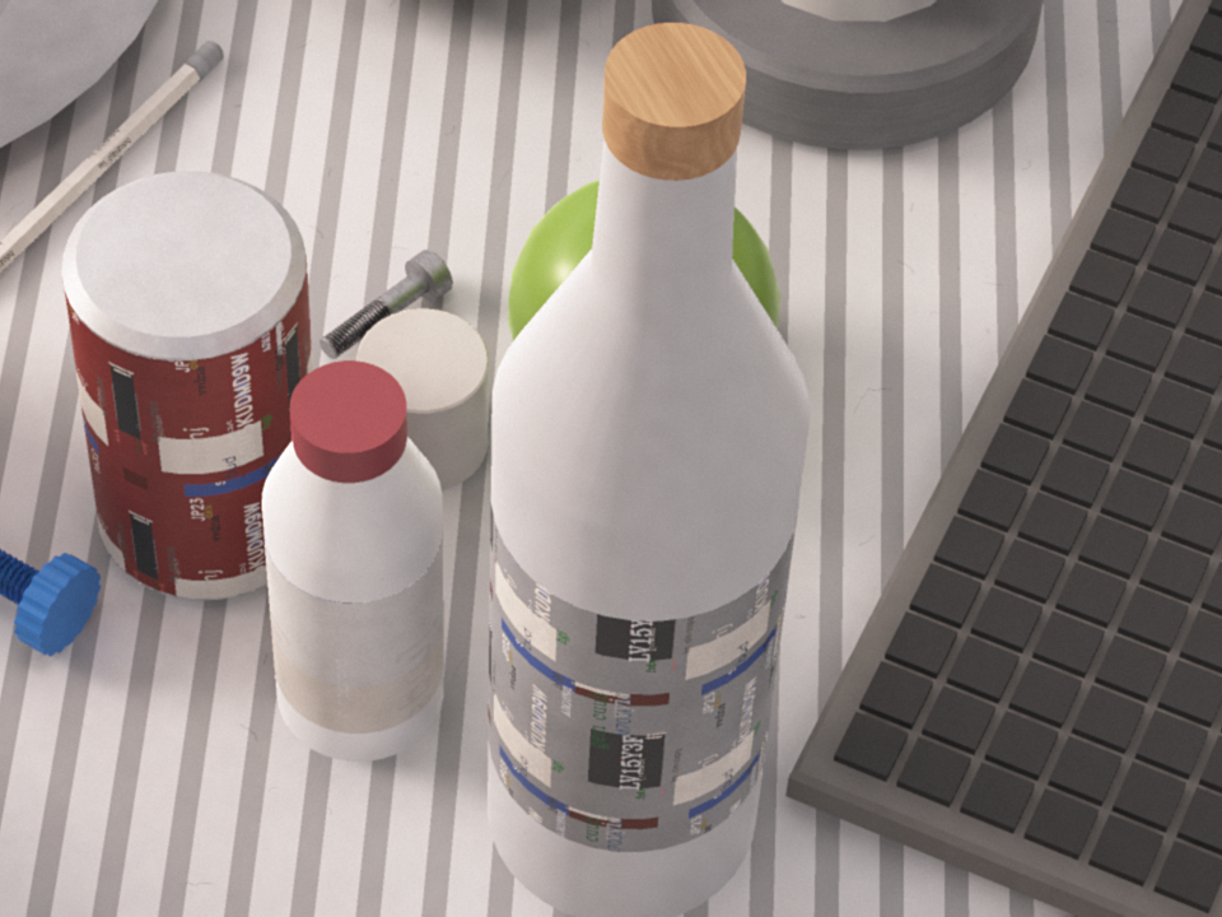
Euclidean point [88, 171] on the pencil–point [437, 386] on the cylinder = 16.2 cm.
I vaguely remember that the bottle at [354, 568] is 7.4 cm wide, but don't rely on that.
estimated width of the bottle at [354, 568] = 4.7 cm.
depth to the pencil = 109.5 cm.
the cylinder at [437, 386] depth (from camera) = 100.6 cm.
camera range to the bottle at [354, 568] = 90 cm.
